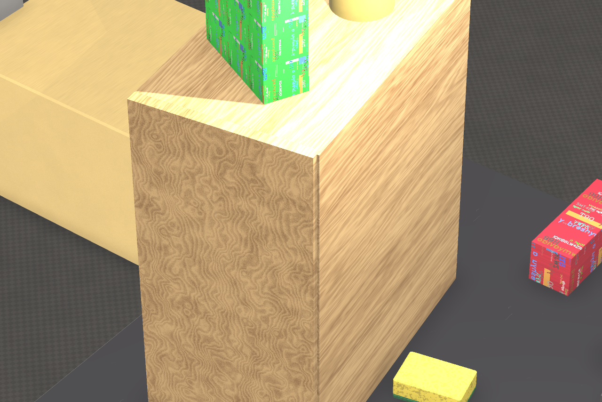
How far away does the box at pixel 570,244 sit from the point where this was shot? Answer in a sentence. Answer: I'd estimate 3.11 metres.
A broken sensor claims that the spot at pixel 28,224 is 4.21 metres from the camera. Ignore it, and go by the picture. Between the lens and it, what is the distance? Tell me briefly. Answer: Roughly 4.24 metres.
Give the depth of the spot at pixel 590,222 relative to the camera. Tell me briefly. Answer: About 3.15 metres.
